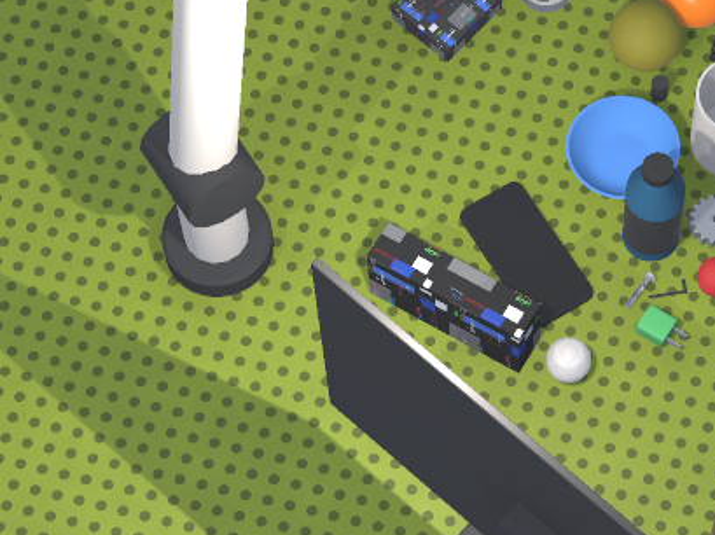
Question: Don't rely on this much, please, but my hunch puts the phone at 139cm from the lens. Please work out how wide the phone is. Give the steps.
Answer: Depth: about 303.9 cm
Edge pixels: (496, 274), (555, 233)
Apparent size = sqrt((555 - 496)^2 + (274 - 233)^2) = 72 px
Focal length: about 3150 px
Real size = depth * apparent size / focal length = 303.9 * 72 / 3150 = 6.9 cm
